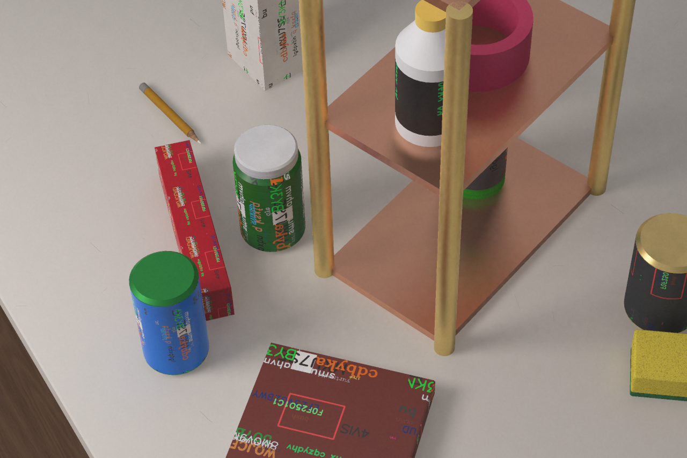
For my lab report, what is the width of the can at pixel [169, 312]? ~6 cm
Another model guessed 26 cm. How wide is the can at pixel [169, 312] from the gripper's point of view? ~6 cm
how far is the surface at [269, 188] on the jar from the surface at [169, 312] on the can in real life ~18 cm
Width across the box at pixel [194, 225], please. ~4 cm
